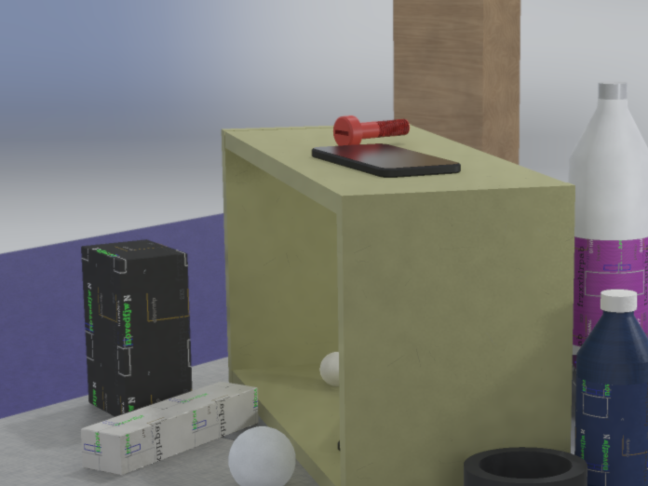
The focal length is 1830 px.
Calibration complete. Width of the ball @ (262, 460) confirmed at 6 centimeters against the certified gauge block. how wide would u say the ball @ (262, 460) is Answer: 6 centimeters
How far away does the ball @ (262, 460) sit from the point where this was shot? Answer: 166 centimeters
